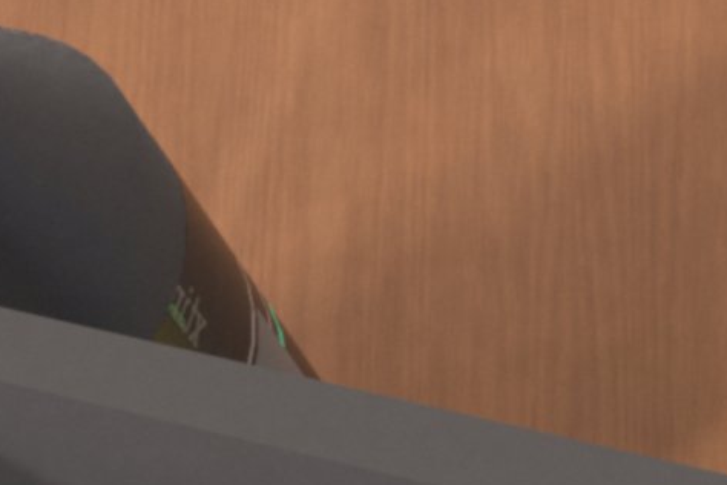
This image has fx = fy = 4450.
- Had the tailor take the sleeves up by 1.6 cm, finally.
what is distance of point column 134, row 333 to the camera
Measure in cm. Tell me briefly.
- It's about 72.5 cm away.
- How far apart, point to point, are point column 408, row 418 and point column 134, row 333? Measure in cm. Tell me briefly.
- Roughly 14 cm in a straight line.
